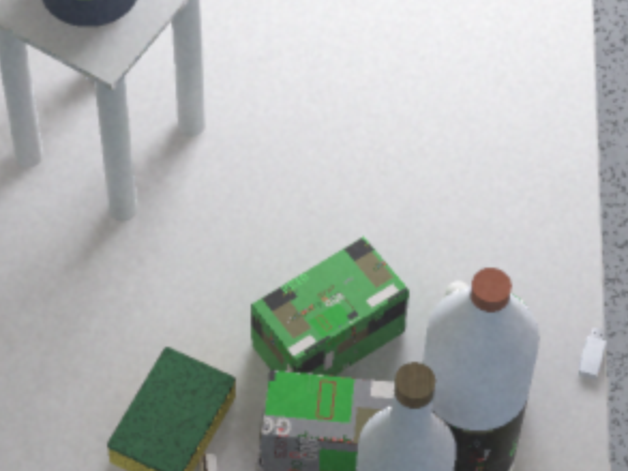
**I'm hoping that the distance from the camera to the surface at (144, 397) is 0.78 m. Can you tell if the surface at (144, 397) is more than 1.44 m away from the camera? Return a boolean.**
True

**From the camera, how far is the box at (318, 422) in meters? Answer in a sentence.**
The depth is 1.84 m.

